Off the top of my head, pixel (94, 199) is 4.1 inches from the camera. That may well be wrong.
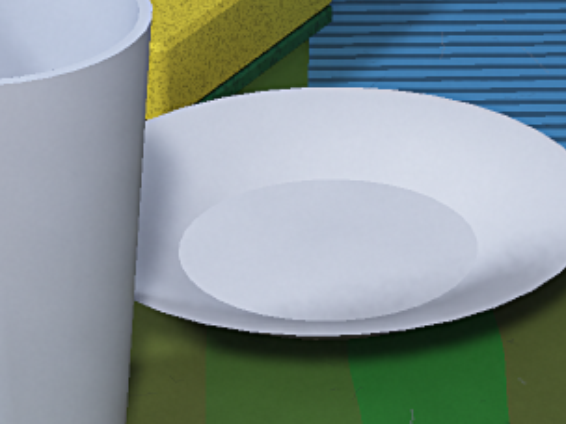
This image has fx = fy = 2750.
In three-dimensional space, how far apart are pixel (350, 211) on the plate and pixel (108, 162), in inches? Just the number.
6.5
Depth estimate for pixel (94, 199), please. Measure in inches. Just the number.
24.8
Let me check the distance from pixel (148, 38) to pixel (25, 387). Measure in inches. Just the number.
3.5
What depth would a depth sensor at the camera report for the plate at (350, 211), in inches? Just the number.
30.8
